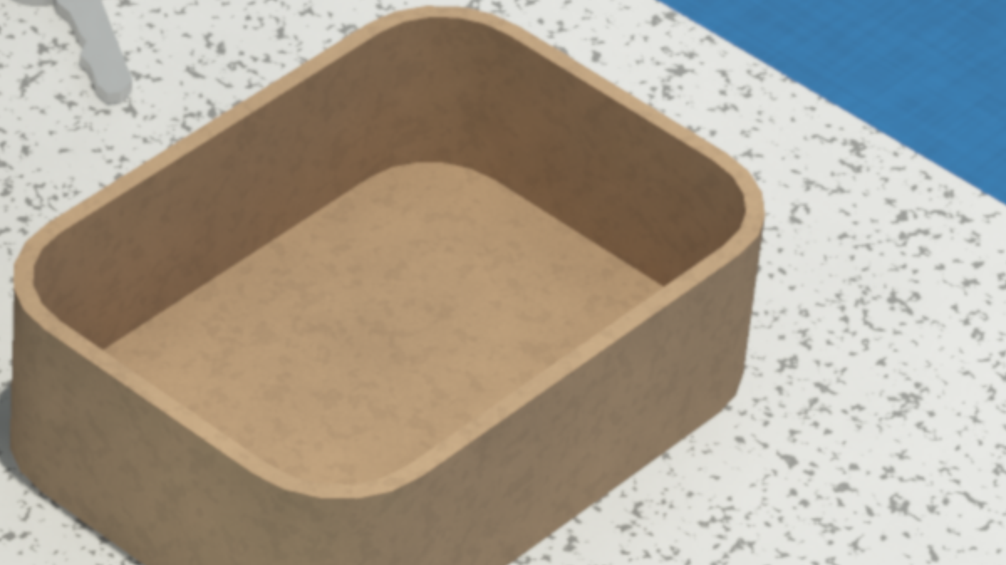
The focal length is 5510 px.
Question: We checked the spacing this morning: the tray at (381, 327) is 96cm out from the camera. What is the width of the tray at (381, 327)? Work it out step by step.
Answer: Depth = 96.0 cm (from the question)
Opposite edges: (92, 527), (664, 115)
Span in pixels = √((664 - 92)² + (527 - 115)²) = 705 px
Physical span = depth · span in pixels / focal length = 96.0 · 705 / 5510 = 12.3 cm
